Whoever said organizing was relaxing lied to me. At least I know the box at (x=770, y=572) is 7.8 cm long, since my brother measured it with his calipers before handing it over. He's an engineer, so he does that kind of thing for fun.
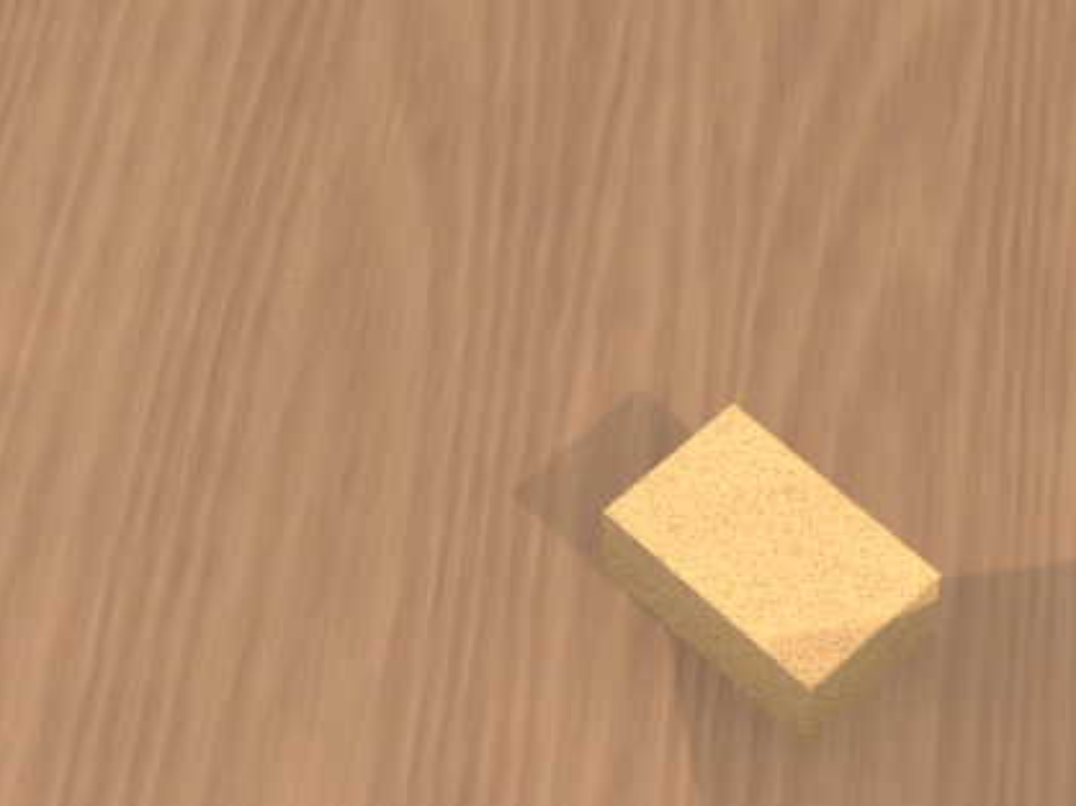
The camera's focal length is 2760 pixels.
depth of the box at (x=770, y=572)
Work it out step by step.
Physical span: about 7.8 cm, as given
Edges: (654, 468), (887, 672)
Span in pixels = sqrt((887 - 654)^2 + (672 - 468)^2) = 310 px
Depth = focal length * physical span / span in pixels = 2760 * 7.8 / 310 = 69.4 cm
